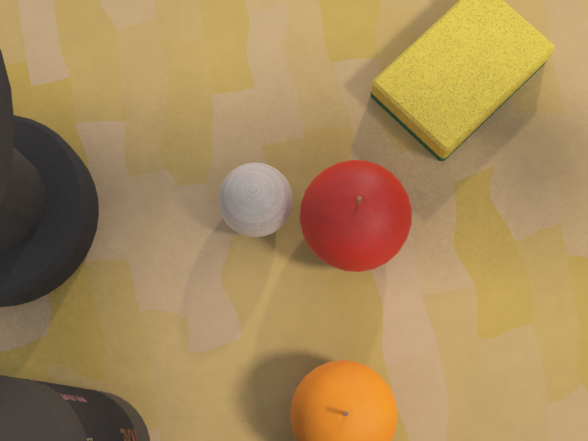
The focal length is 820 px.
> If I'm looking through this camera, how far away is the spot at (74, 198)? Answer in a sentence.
I'd estimate 518 millimetres.
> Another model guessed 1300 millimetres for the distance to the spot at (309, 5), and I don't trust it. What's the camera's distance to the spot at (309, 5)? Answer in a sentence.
That's 586 millimetres.
